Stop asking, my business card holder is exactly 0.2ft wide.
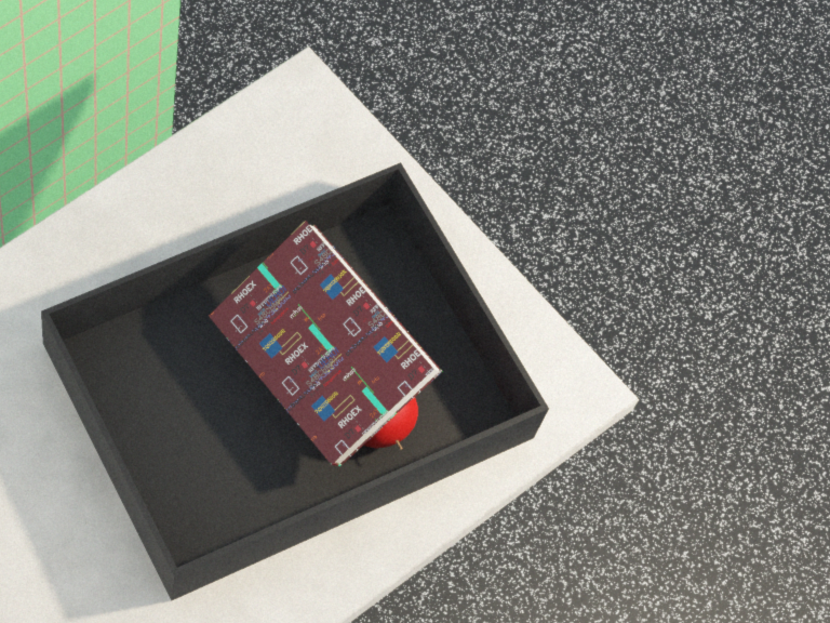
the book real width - 0.5ft
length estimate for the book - 0.7ft
